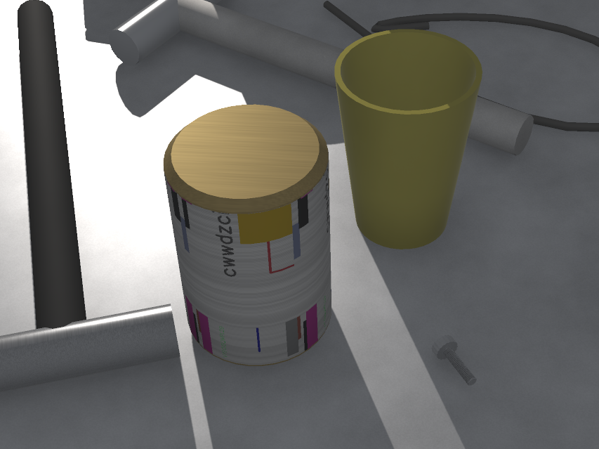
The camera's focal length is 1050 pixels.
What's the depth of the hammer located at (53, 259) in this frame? Depth: 54.2 cm.
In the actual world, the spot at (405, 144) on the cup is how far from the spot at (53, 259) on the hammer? approx 18.9 cm
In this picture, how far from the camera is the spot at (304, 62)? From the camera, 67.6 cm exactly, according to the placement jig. It's 67.6 cm.
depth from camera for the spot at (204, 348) The depth is 52.2 cm.
